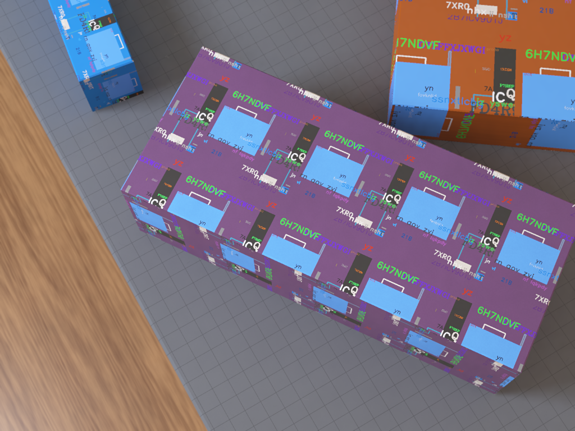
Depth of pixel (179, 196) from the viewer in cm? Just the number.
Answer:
56.8
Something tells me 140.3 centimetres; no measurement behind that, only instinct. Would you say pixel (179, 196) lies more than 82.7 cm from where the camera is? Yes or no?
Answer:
no
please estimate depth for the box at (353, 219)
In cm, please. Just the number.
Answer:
56.3
